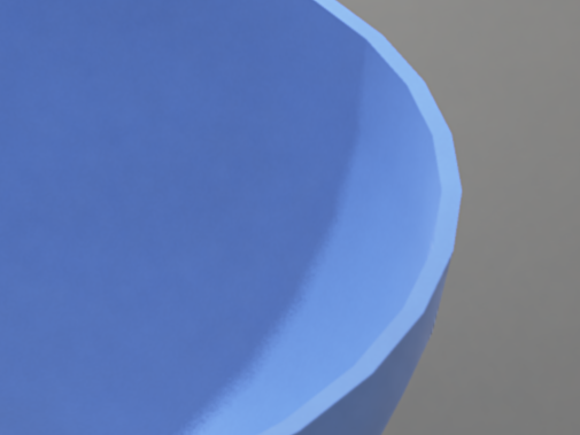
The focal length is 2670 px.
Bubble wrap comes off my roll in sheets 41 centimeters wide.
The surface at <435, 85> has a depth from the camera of 57.8 centimeters.
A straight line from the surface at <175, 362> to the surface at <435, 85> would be 13 centimeters long.
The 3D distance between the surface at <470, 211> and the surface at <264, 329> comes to 8.8 centimeters.
